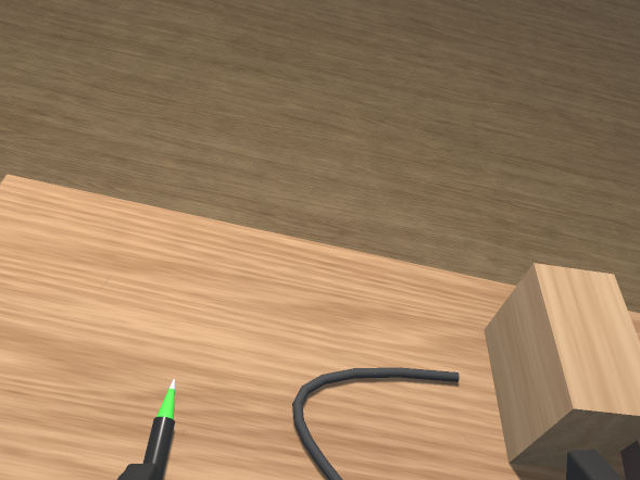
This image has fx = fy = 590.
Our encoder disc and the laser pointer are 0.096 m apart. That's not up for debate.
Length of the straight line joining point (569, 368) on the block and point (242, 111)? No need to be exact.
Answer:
1.52 m.
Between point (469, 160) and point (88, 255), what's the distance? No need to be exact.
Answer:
1.53 m.
